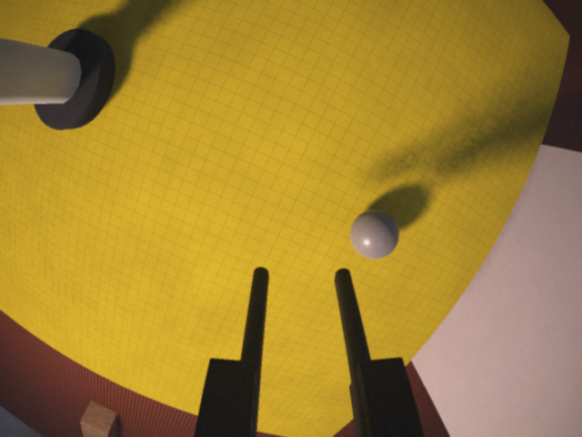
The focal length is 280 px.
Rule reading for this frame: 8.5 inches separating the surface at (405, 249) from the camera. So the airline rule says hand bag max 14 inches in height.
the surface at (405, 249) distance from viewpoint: 8.5 inches
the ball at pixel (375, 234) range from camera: 6.8 inches
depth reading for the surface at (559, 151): 15.7 inches
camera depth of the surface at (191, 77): 6.5 inches
